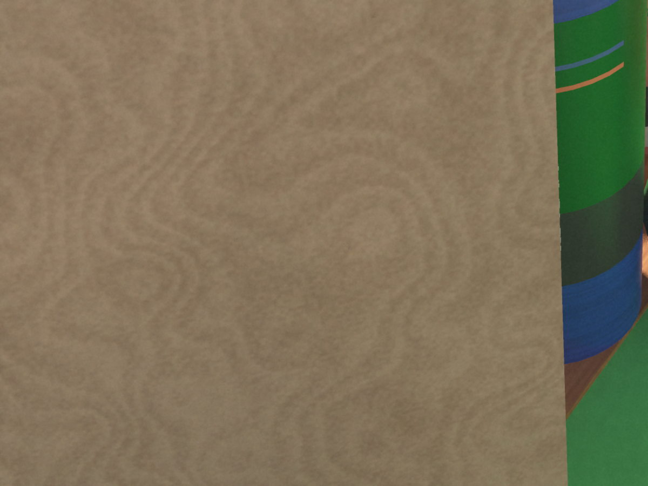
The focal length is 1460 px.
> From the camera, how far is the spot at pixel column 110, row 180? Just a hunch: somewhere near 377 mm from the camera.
Roughly 292 mm.
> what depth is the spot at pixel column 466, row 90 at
Roughly 299 mm.
